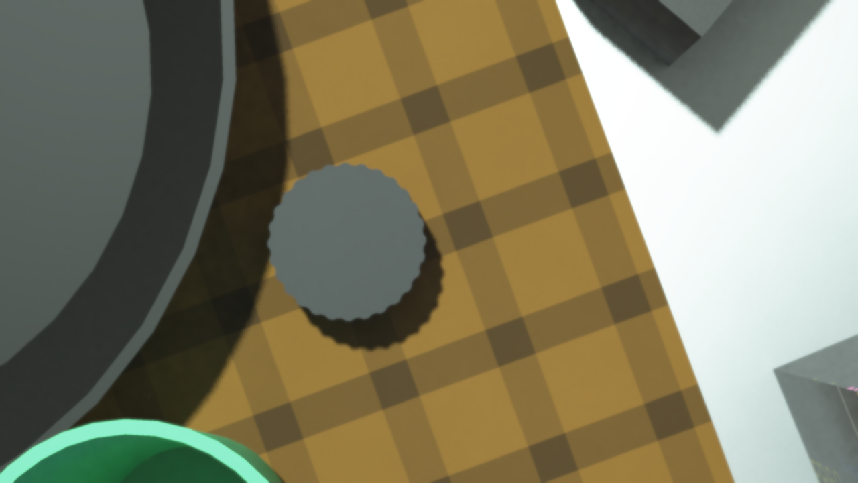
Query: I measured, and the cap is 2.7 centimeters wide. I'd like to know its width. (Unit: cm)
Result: 2.7 centimeters
